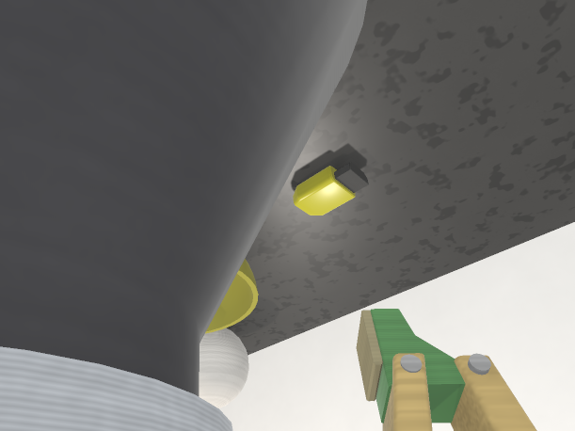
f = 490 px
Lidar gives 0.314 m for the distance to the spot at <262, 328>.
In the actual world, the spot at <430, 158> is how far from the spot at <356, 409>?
0.449 m.
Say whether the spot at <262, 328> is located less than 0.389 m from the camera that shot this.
Yes.
